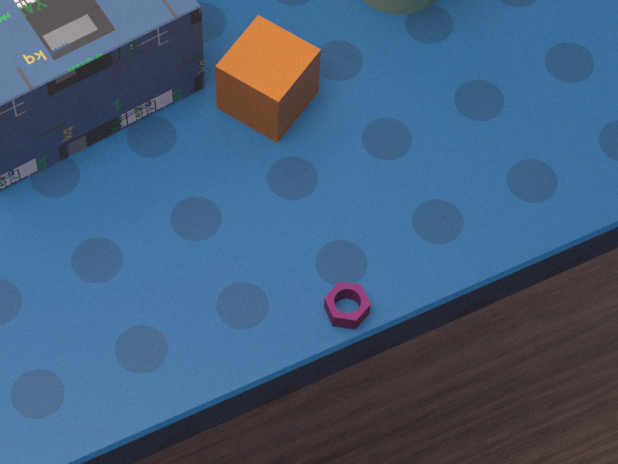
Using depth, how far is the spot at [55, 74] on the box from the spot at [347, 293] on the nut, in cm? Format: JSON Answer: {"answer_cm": 17.4}
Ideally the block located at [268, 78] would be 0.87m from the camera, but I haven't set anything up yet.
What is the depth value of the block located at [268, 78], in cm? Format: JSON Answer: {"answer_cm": 86.4}
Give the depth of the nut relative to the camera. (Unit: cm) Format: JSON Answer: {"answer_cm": 84.1}
